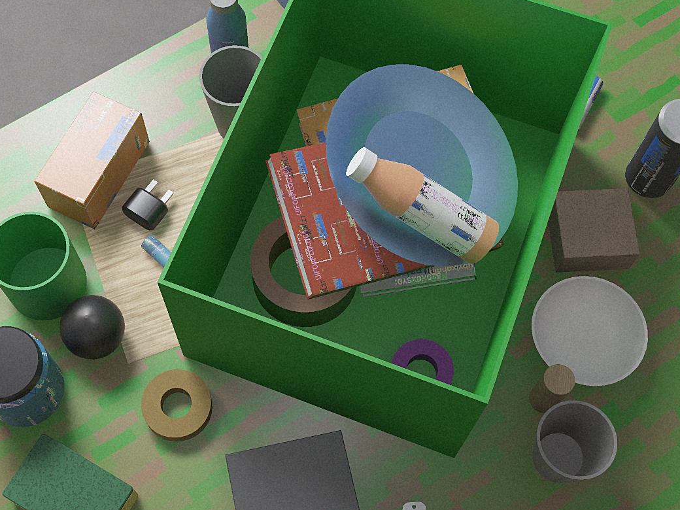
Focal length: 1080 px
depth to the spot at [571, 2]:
132.2 centimetres
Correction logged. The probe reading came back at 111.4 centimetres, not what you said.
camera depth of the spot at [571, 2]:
111.4 centimetres
